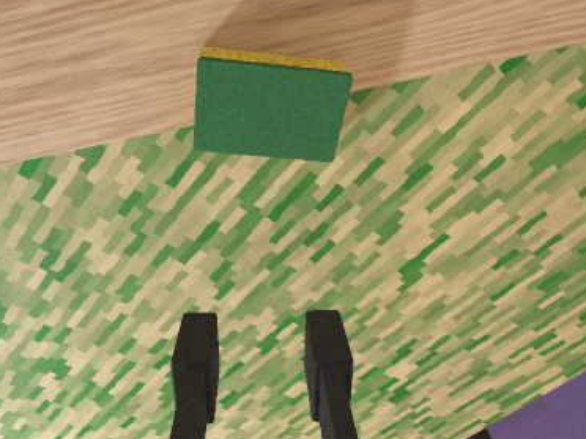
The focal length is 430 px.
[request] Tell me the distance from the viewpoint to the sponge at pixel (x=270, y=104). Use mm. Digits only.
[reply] 317
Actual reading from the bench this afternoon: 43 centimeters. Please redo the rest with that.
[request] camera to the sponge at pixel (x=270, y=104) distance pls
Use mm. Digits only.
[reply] 430
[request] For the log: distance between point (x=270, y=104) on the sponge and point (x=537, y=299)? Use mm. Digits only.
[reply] 553
